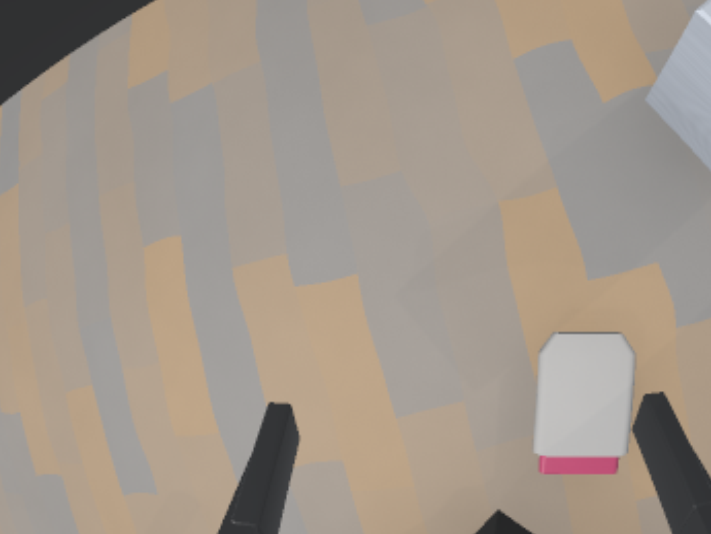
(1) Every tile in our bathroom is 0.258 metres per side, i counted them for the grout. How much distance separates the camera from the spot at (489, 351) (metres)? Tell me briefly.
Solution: Measured from the camera, the spot at (489, 351) is 0.15 metres away.
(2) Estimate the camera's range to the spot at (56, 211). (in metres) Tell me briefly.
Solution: Seen from the camera, the spot at (56, 211) lies at a depth of 0.218 metres.
